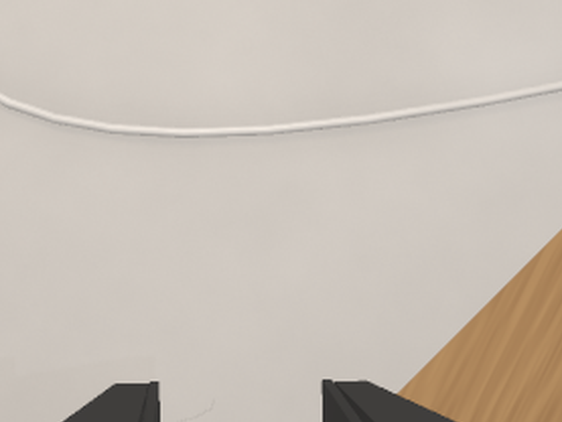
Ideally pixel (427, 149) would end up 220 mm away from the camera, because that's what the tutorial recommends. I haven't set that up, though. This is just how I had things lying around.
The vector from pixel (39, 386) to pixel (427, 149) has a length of 146 mm.
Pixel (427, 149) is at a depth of 217 mm.
